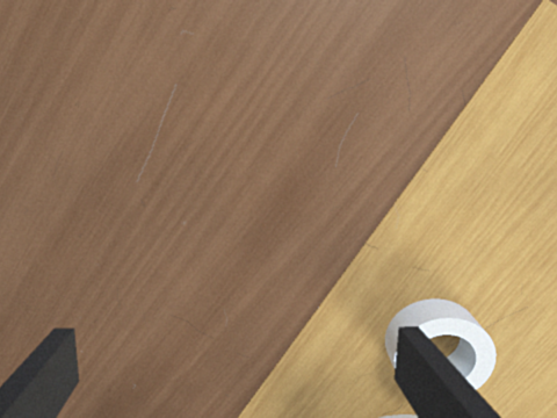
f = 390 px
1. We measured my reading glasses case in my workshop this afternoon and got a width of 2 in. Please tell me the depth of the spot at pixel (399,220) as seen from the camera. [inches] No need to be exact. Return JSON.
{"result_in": 8}
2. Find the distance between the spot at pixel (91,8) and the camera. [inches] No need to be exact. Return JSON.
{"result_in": 7}
